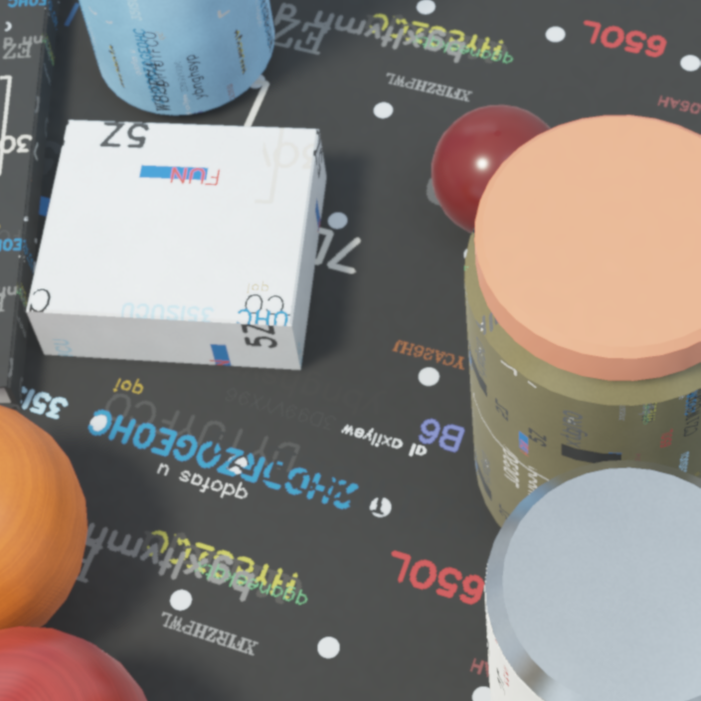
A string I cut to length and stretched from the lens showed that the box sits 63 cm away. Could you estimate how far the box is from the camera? That's given as 63 cm.
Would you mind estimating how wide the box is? 9 cm wide.
